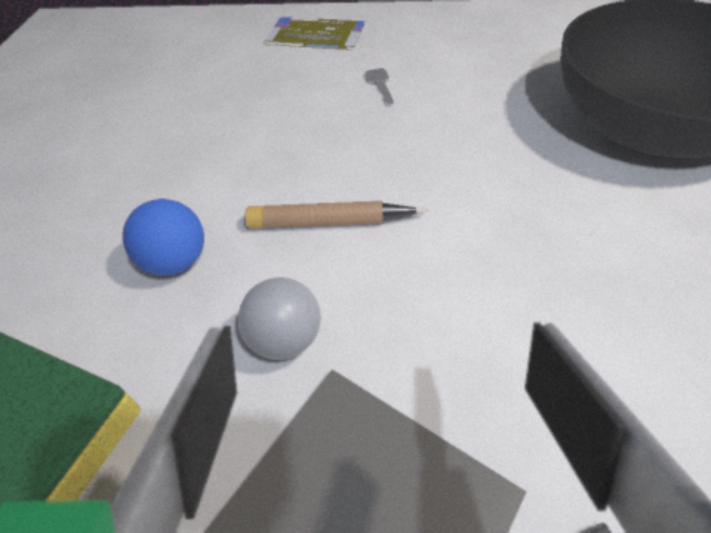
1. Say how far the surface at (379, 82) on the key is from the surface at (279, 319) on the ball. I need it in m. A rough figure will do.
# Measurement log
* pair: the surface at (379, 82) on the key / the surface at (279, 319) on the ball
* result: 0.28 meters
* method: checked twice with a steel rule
It comes to 0.28 meters.
